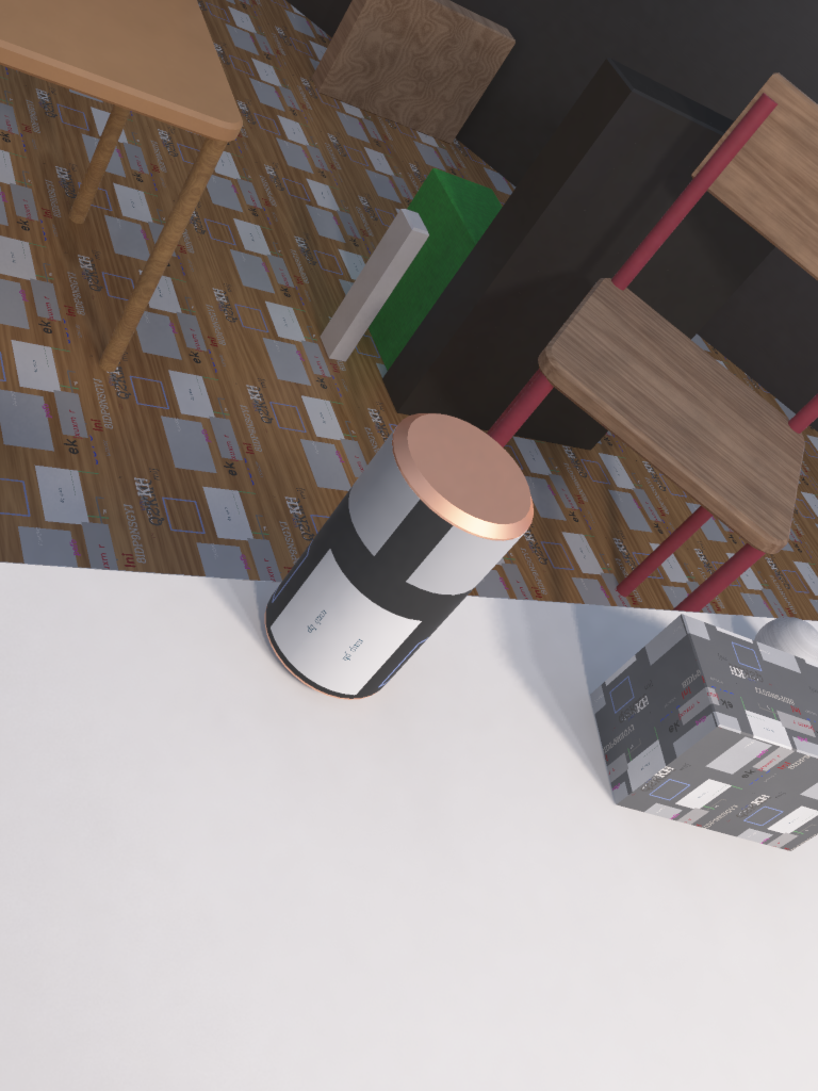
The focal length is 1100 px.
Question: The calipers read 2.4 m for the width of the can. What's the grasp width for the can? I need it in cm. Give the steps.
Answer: 2.4 m can't be right, so I'll go by the picture.
Depth ≈ 44.9 cm
Opposite edges: (337, 506), (453, 611)
Size in the image = √((453 - 337)² + (611 - 506)²) = 156 px
Real size = depth × size in the image / focal length = 44.9 × 156 / 1100 = 6.4 cm
